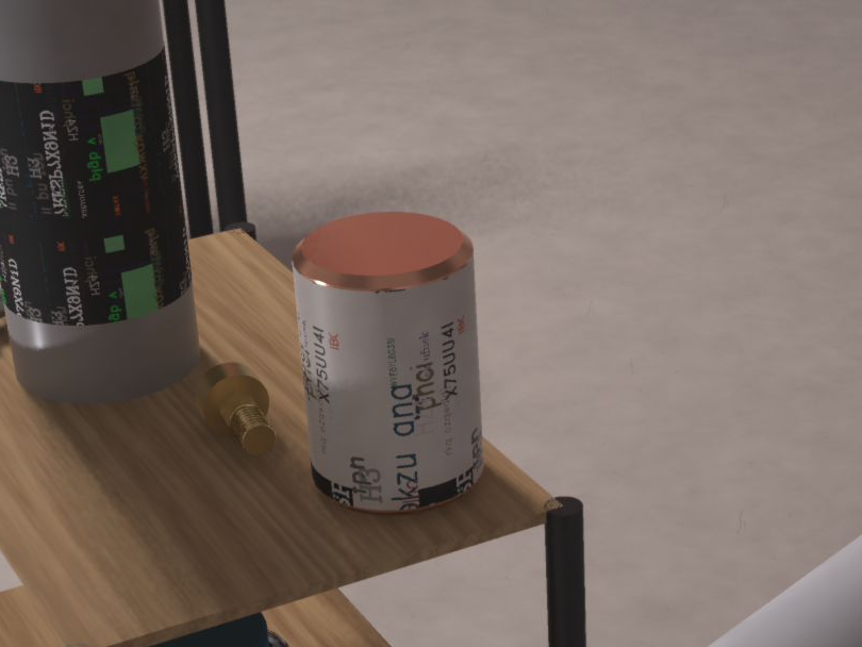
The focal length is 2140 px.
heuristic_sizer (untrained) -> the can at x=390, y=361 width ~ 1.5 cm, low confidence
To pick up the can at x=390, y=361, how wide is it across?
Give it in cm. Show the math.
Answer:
Depth ≈ 88.2 cm
Opposite edges: (302, 370), (478, 356)
Apparent size = √((478 − 302)² + (370 − 356)²) = 177 px
Real size = depth × apparent size / focal length = 88.2 × 177 / 2140 = 7.3 cm
